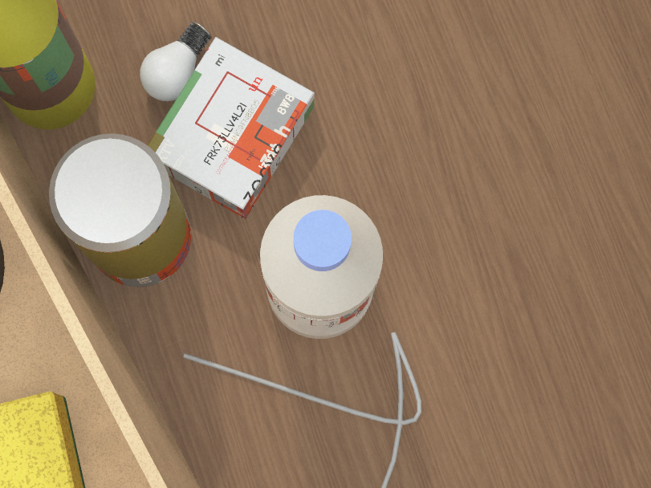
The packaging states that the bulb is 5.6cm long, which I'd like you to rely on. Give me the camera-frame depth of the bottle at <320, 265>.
approx. 60.6cm
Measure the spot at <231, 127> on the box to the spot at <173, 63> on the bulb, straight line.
approx. 5.5cm
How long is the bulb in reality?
5.6cm
